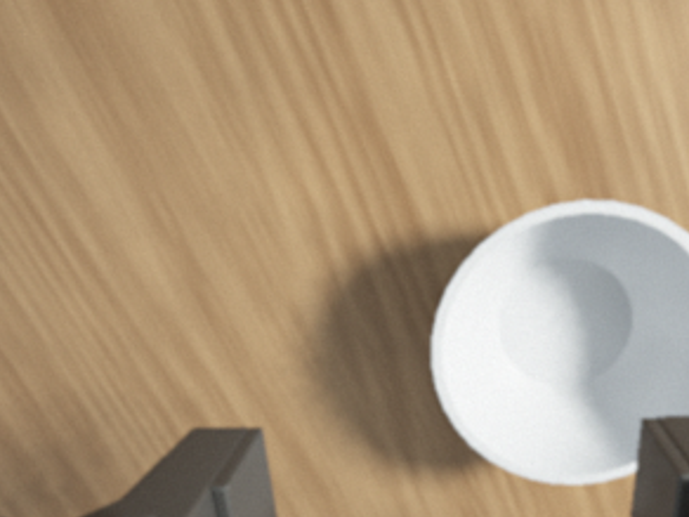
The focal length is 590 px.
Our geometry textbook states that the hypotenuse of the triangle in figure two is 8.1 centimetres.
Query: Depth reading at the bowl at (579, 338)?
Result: about 19.3 centimetres
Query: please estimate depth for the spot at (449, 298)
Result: about 16.9 centimetres
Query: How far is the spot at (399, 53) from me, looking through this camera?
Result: about 19.4 centimetres
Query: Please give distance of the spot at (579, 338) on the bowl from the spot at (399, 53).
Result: about 10.7 centimetres
